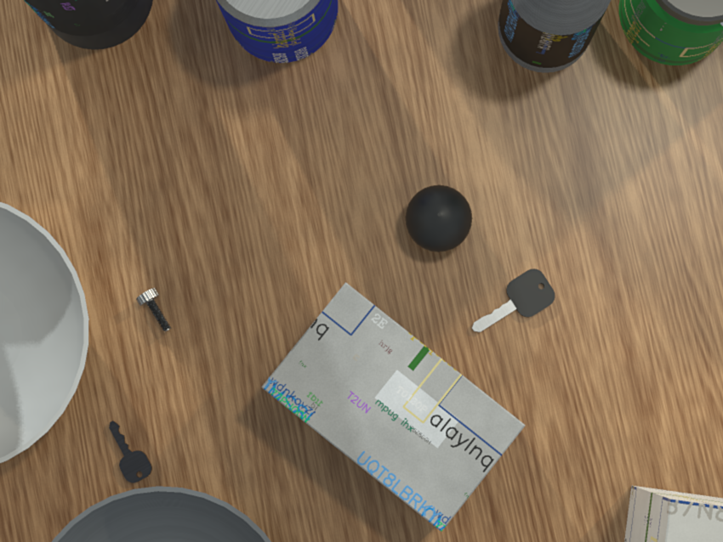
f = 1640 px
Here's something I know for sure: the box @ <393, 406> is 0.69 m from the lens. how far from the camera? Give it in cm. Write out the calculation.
Distance ≈ 69.0 cm (your figure)
No estimate is needed, so the answer is 69.0 cm.
